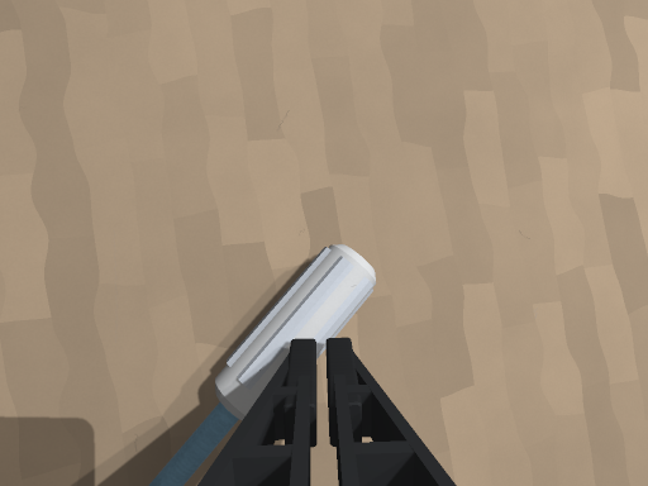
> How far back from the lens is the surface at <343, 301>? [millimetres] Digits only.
137
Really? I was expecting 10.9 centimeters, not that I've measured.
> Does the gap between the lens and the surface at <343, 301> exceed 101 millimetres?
yes
